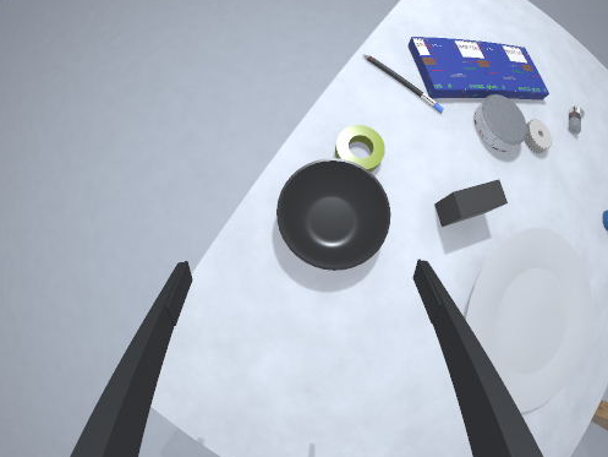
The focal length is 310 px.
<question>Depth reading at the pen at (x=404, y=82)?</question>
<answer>It's roughly 40 cm from the lens.</answer>
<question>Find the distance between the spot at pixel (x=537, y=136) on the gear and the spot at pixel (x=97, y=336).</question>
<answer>Somewhere around 145 cm.</answer>
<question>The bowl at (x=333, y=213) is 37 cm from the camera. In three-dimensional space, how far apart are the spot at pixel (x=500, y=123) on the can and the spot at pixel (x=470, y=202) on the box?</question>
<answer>Straight line: 16 cm.</answer>
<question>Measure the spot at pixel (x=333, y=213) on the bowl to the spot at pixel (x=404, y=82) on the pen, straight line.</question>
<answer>It comes to 23 cm.</answer>
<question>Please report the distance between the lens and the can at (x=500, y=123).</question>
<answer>It's 36 cm away.</answer>
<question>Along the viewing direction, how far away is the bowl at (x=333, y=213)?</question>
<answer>37 cm from the camera.</answer>
